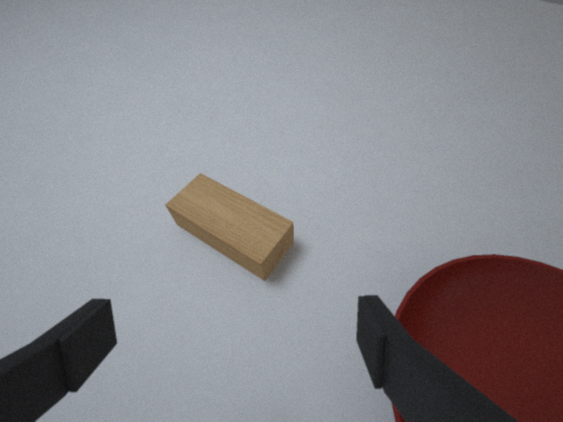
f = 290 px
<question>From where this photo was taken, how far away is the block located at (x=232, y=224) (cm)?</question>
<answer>25.2 centimetres.</answer>
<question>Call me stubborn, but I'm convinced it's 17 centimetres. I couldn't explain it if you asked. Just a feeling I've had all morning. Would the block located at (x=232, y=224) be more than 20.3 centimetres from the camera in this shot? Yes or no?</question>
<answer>Yes.</answer>
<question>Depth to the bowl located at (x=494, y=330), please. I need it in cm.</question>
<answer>22 centimetres.</answer>
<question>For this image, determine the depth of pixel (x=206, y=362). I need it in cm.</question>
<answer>22.1 centimetres.</answer>
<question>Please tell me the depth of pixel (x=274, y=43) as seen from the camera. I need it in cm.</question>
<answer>51.7 centimetres.</answer>
